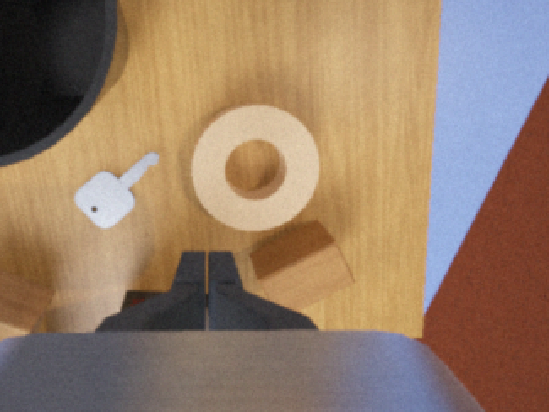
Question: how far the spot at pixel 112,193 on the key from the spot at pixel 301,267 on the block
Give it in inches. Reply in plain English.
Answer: Approximately 4.2 inches.

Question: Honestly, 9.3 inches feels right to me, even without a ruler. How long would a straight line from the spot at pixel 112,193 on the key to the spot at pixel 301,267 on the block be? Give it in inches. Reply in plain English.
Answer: They're about 4.2 inches apart.

